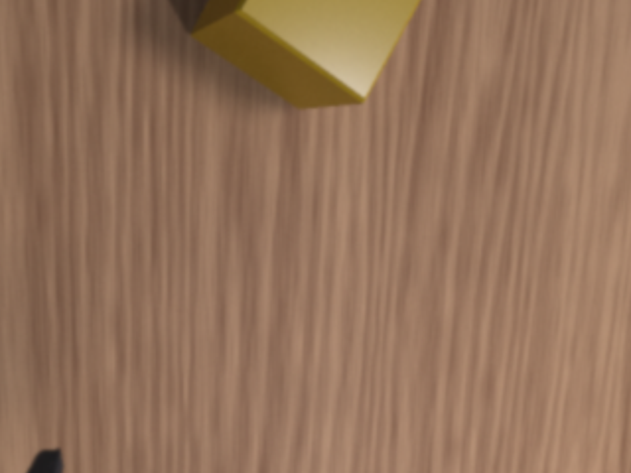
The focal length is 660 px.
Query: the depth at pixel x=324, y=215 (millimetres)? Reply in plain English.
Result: The camera is 250 mm from pixel x=324, y=215.
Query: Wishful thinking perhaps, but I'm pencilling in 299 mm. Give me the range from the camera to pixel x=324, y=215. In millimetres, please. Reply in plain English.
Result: Around 250 mm.
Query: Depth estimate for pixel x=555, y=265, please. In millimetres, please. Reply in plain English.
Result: Estimated at 303 mm.
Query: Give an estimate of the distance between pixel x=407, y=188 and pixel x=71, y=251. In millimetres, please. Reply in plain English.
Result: Roughly 129 mm.
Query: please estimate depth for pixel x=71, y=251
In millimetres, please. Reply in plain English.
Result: That's 209 mm.
